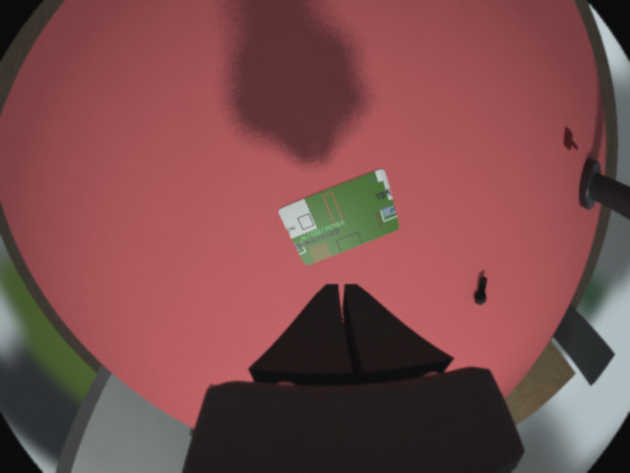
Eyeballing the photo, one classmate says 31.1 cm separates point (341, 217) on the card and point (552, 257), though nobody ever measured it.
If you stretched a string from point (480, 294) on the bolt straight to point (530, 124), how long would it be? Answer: 20.5 cm
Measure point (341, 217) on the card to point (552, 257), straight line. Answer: 38.6 cm
